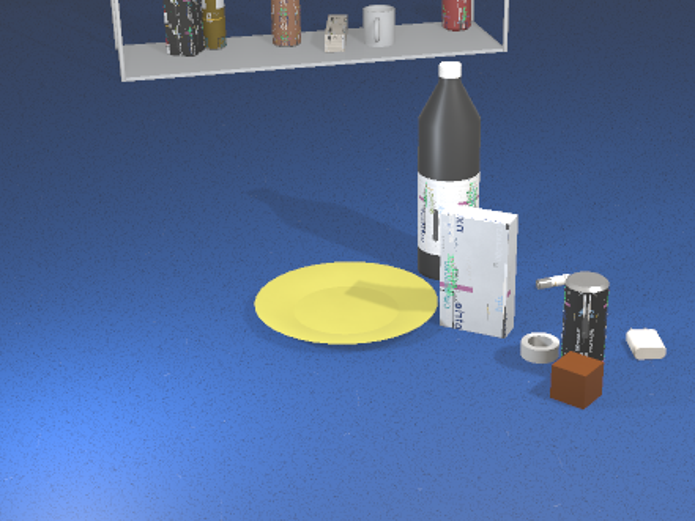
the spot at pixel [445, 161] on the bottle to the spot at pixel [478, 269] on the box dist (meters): 0.19
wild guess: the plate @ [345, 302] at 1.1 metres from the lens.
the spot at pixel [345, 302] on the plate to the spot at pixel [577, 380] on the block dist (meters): 0.4
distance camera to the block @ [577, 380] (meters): 1.56
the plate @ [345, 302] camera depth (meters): 1.83
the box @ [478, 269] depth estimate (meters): 1.71
